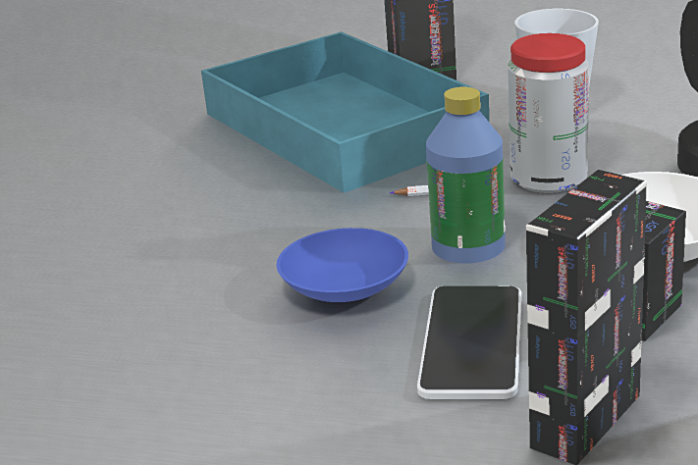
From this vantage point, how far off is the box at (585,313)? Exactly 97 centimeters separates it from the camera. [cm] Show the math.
Distance = 97.0 cm (as stated)
Answer: 97.0 cm
